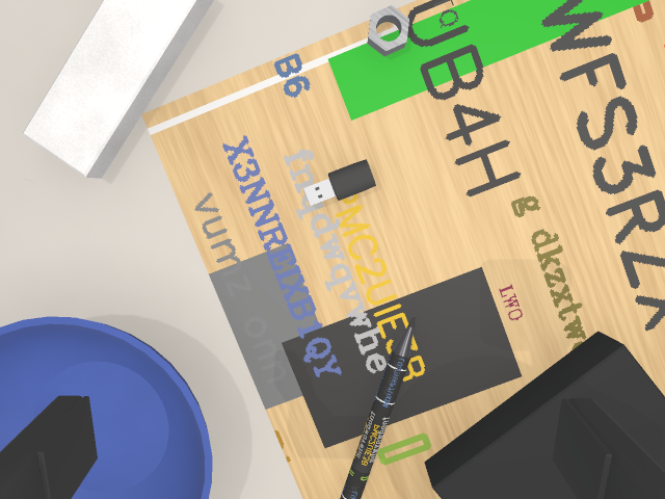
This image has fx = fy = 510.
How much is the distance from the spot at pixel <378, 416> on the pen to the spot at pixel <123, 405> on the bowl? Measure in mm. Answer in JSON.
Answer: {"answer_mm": 117}
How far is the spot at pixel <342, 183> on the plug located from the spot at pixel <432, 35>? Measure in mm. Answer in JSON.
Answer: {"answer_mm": 75}
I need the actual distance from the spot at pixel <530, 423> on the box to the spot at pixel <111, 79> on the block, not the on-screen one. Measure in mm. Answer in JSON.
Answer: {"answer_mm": 223}
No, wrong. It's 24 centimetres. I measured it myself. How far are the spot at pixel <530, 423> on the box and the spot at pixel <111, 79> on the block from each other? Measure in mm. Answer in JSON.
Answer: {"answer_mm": 240}
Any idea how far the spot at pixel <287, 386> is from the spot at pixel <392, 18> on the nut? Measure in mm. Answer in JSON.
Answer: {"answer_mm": 181}
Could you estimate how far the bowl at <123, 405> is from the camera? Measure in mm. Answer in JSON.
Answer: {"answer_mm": 250}
